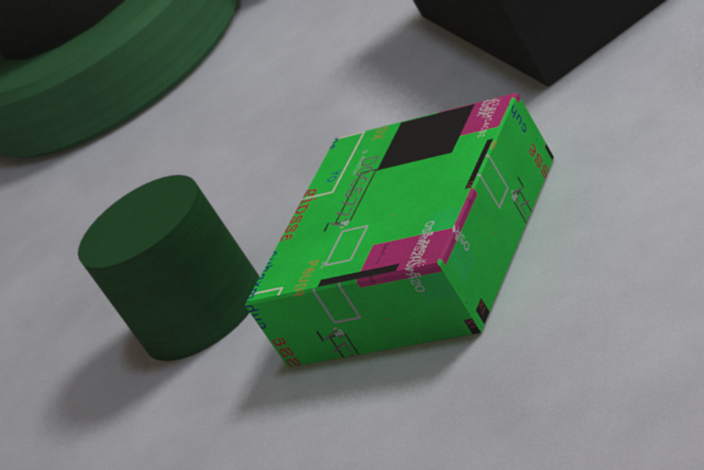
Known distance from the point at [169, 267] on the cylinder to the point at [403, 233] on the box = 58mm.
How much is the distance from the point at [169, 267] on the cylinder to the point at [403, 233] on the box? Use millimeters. 58mm
